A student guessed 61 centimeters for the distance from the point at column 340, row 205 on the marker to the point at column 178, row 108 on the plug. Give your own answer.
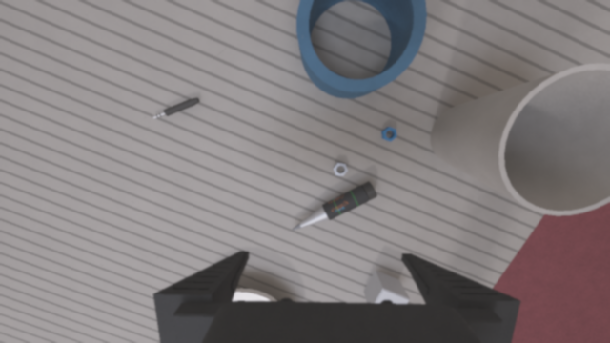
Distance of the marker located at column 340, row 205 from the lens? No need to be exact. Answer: about 22 centimeters
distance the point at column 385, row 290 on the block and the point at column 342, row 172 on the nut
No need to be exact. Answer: about 13 centimeters
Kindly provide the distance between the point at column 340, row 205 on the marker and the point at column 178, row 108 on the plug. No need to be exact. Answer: about 19 centimeters
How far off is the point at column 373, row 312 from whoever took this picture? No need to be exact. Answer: about 7 centimeters
